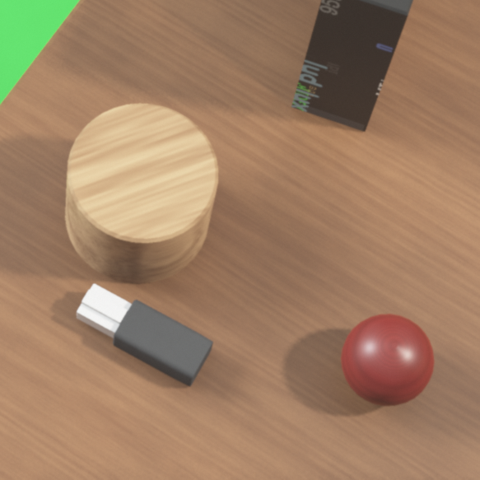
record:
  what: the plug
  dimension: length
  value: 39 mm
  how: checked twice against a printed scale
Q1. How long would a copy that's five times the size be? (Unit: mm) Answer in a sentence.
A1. It works out to 195 mm.

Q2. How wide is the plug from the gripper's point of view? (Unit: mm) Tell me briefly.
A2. 15 mm wide.

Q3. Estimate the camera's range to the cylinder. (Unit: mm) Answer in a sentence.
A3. It's 581 mm away.

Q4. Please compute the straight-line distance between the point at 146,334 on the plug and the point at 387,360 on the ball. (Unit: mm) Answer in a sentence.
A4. It comes to 68 mm.

